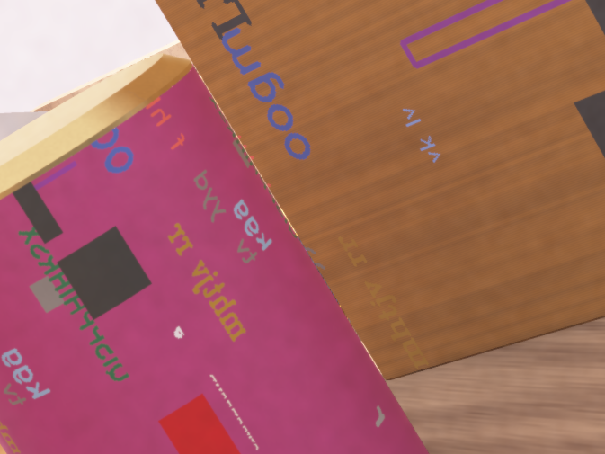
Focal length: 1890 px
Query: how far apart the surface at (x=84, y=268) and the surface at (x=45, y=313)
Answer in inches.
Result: Roughly 0.5in.
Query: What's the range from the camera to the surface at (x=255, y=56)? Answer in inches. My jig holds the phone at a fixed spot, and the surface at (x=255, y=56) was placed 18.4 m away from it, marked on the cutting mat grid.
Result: 18.4 m can't be right. It looks like about 18.4in.
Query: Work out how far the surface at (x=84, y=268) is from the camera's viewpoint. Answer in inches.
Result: Roughly 13.8in.
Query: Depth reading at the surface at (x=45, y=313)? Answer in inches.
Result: Roughly 13.9in.
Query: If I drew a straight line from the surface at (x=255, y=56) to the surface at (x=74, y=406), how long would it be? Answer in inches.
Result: Roughly 5.4in.
